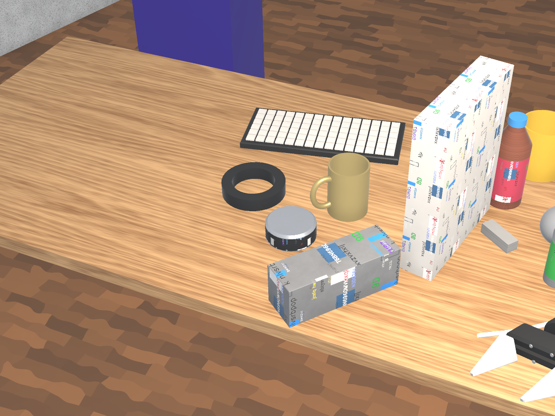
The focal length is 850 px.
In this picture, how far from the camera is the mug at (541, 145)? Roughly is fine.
It's about 1.5 m away.
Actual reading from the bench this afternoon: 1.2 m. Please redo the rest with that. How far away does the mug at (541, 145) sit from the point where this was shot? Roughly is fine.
No need to estimate: it's 1.2 m.
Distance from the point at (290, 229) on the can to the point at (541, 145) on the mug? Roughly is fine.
Straight line: 0.4 m.
